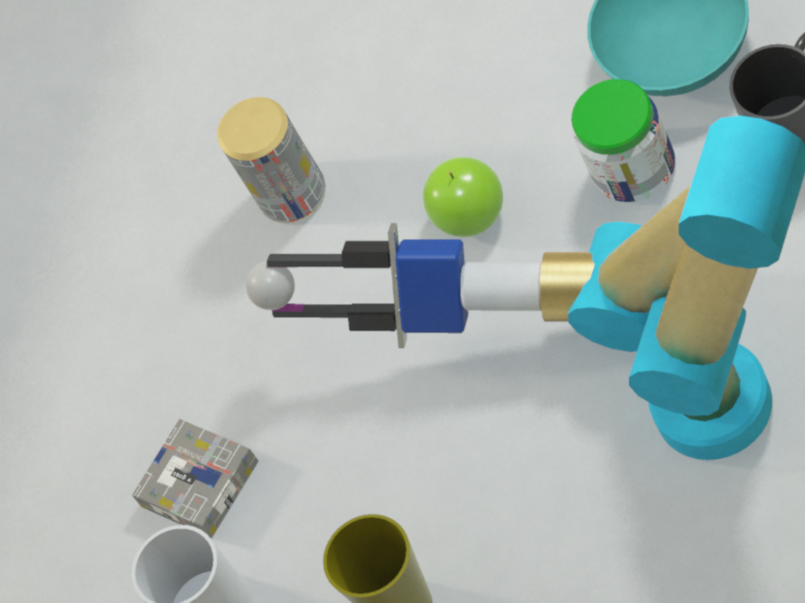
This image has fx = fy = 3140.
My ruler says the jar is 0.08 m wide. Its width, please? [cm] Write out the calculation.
True size = 8.0 cm (given)
So the width is 8.0 cm.
